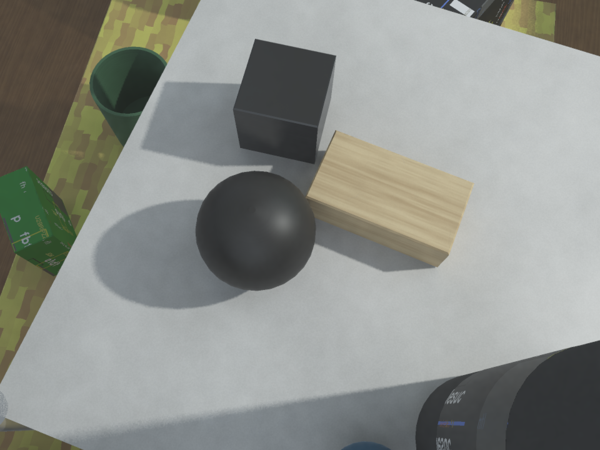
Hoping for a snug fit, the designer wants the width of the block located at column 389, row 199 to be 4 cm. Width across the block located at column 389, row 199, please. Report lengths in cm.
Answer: about 4.4 cm
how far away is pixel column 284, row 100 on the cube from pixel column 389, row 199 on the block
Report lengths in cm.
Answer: about 6.8 cm
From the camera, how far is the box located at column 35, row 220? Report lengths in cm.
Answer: about 48.6 cm
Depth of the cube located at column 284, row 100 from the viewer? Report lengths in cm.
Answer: about 26.7 cm
